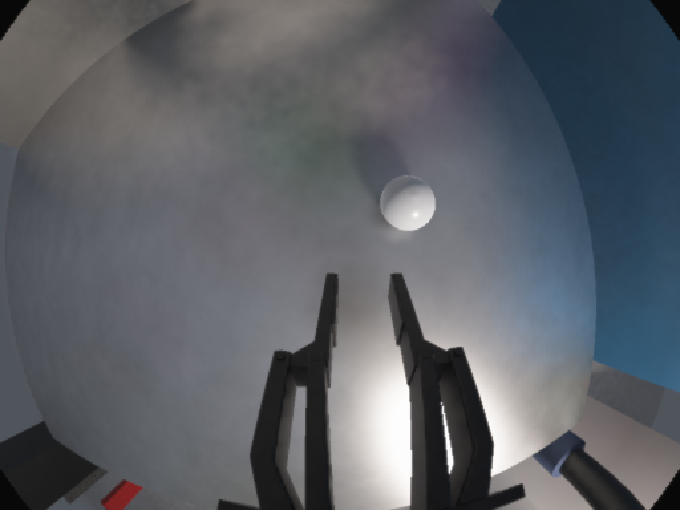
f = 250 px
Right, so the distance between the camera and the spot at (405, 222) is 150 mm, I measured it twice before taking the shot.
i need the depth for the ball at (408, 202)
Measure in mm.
143 mm

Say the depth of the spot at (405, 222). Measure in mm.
150 mm

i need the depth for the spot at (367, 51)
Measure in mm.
184 mm

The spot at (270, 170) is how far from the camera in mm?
181 mm

